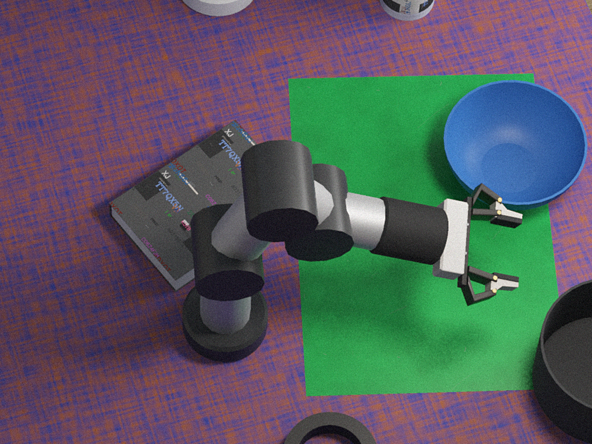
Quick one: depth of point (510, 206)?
Approx. 9.4 ft.
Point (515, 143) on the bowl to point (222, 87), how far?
Approx. 1.2 ft.
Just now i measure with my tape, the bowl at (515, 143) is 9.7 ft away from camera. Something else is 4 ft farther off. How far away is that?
13.7 ft.
